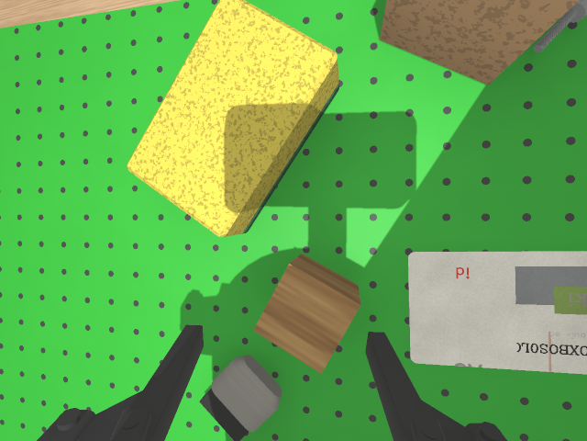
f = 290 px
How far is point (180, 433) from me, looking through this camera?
Depth: 16.4 centimetres.
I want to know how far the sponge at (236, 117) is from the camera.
It's 12.2 centimetres away.
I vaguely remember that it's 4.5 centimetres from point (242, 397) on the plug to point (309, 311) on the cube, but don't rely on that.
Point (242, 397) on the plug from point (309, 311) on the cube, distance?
Roughly 6.7 centimetres.
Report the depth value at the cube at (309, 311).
11.6 centimetres or so.
